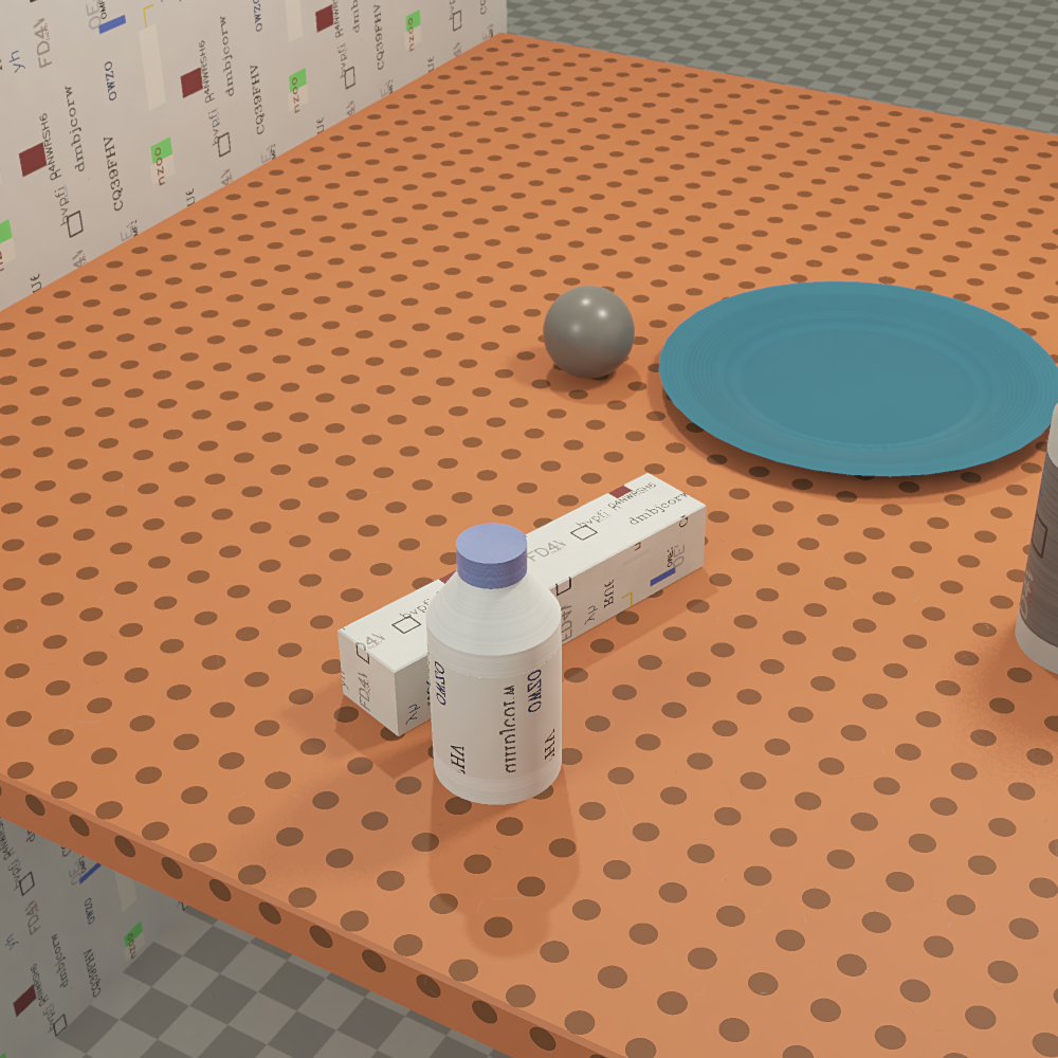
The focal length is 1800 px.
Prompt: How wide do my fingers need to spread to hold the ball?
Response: 55 millimeters.

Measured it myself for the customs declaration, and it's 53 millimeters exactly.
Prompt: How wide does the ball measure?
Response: 53 millimeters.

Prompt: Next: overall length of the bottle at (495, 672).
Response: 123 millimeters.

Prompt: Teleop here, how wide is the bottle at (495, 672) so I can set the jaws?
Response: 55 millimeters.

